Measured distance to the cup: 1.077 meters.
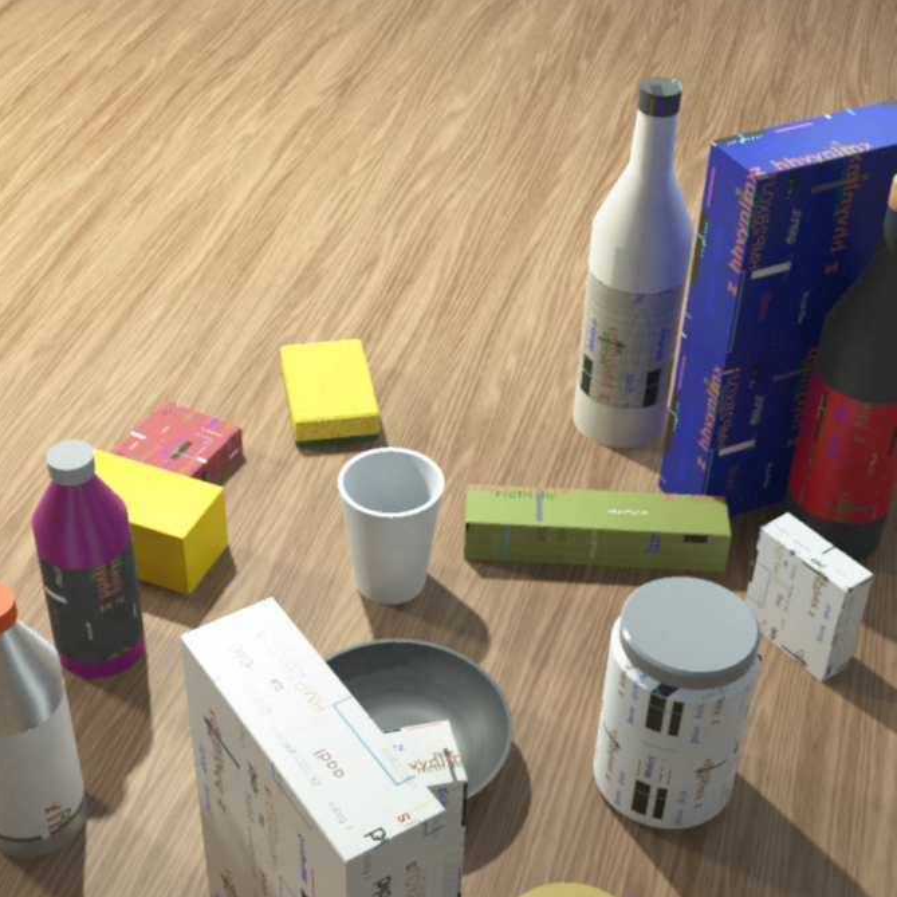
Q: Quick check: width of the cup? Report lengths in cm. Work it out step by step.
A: Depth ≈ 107.7 cm (your figure)
Opposite edges: (348, 533), (436, 517)
Apparent size = √((436 − 348)² + (533 − 517)²) = 89 px
Focal length ≈ 1550 px
Real size = depth × apparent size ÷ focal length = 107.7 × 89 ÷ 1550 = 6.2 cm
